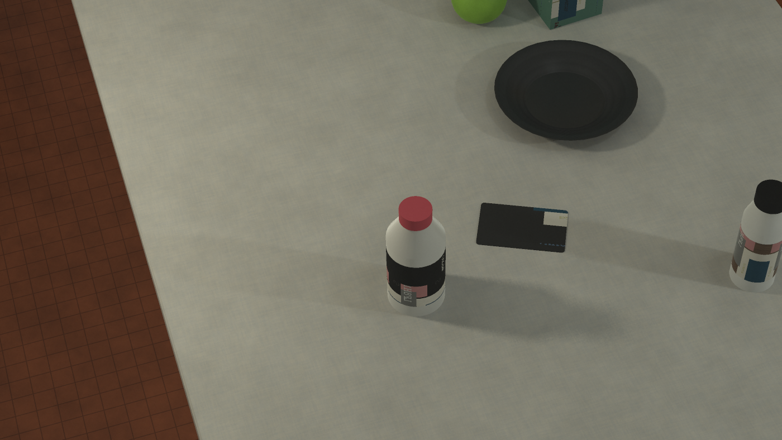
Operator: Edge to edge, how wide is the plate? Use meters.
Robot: 0.15
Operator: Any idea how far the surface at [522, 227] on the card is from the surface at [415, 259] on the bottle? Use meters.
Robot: 0.17
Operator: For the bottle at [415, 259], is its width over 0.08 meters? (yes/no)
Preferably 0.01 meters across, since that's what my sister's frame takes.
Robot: no
